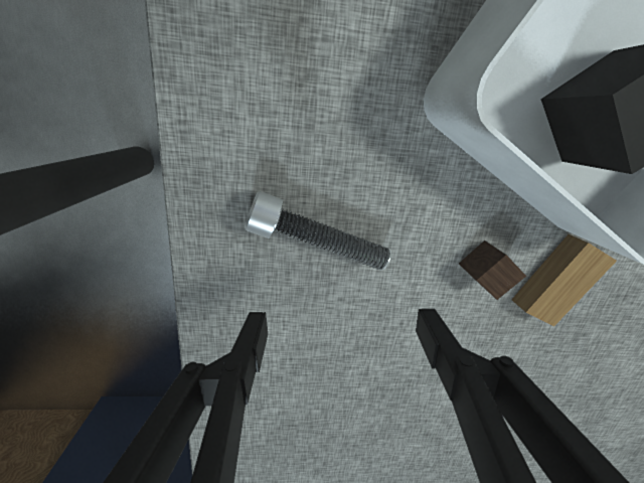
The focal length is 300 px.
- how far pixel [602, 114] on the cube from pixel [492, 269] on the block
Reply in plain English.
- ~12 cm
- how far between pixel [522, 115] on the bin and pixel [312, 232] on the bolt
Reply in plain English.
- Straight line: 17.8 cm.
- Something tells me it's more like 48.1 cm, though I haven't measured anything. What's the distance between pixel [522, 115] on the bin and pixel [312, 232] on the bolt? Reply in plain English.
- 17.8 cm
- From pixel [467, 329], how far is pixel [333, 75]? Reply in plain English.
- About 26.2 cm, straight-line.
